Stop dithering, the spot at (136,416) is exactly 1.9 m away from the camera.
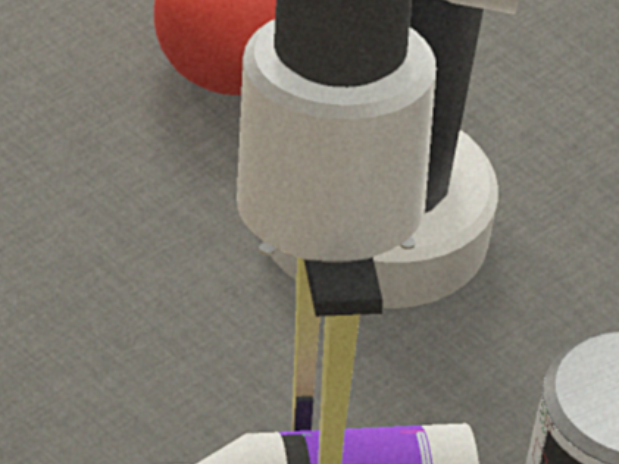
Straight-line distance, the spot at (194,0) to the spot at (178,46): 0.02 m.
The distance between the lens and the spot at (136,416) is 1.9 m.
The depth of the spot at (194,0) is 2.01 m.
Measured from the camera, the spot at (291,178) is 1.42 m away.
